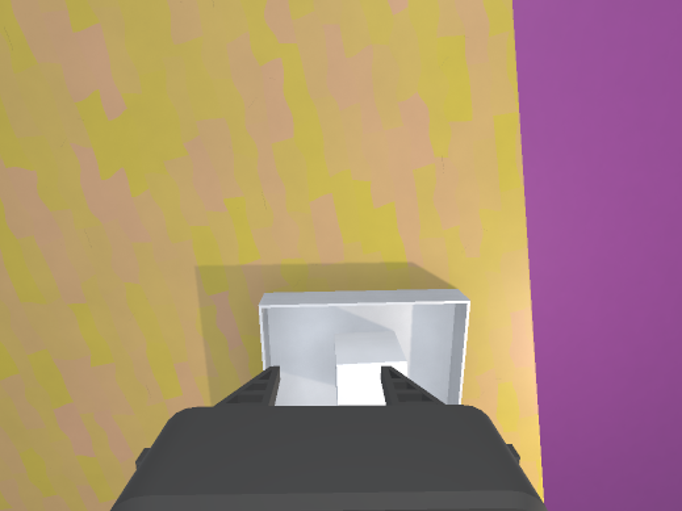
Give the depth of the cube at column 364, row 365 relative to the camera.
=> 11.8 inches, roughly.
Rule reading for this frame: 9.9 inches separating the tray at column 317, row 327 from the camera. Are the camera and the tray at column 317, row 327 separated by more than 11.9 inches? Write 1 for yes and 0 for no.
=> 0
